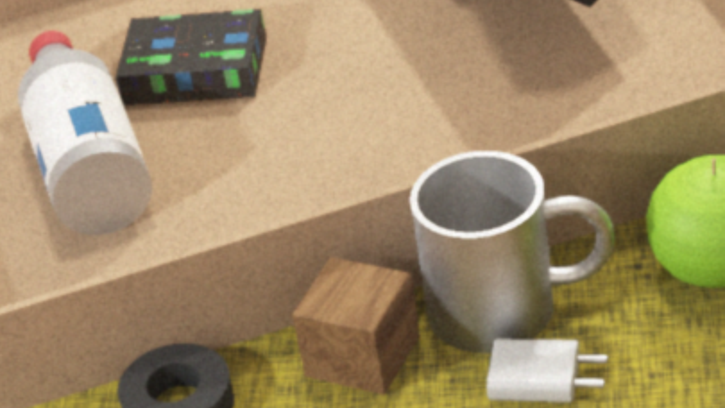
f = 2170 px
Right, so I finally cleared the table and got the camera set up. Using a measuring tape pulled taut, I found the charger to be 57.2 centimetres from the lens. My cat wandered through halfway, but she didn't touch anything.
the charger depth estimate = 57.2 centimetres
